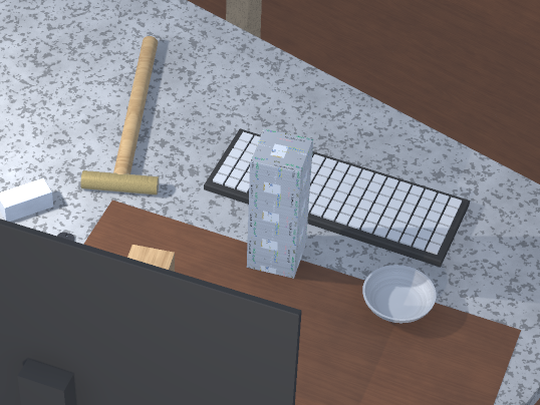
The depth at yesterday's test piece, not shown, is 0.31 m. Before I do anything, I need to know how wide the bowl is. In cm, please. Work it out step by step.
Distance ≈ 210.9 cm
Edges: (363, 293), (435, 293)
Apparent size = 435 - 363 = 72 px
Focal length ≈ 1570 px
Physical size = distance · apparent size / focal length = 210.9 · 72 / 1570 = 9.7 cm
